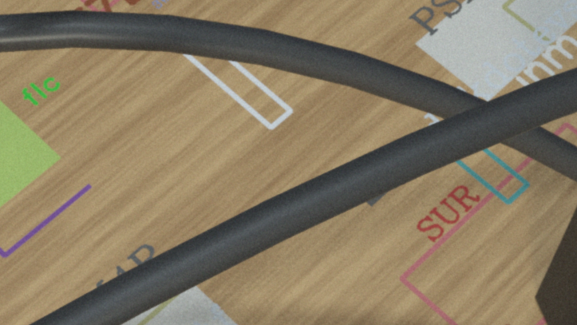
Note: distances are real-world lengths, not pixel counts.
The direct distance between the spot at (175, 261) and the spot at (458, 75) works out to 287 millimetres.
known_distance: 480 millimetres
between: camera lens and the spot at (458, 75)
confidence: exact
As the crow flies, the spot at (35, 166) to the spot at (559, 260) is 169 millimetres.
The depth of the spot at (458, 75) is 480 millimetres.
